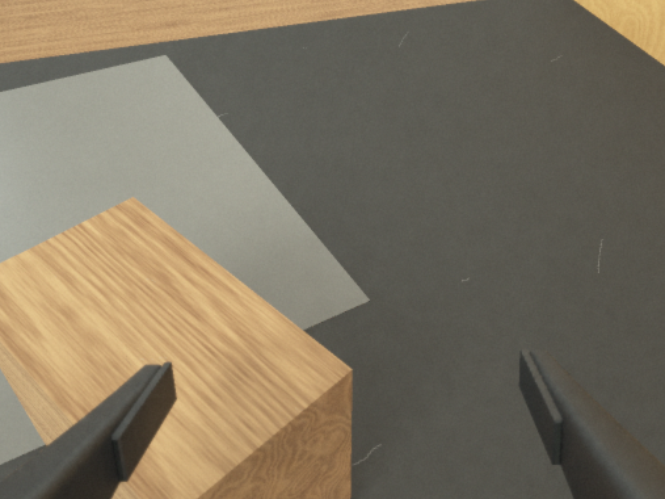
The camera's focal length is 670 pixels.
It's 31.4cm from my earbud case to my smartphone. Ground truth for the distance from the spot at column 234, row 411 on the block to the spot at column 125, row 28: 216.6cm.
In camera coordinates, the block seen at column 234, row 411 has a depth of 14.1cm.
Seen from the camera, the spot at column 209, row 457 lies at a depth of 13.3cm.
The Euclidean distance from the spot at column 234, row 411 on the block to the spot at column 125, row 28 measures 216.6cm.
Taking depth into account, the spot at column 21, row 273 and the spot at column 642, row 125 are 30.4cm apart.
